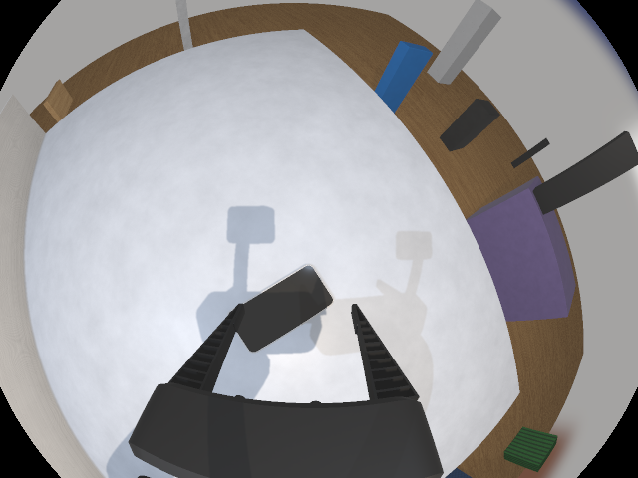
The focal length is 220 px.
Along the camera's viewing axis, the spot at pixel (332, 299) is 12.1 inches out.
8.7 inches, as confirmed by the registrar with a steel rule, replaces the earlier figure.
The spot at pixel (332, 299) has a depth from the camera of 8.7 inches.
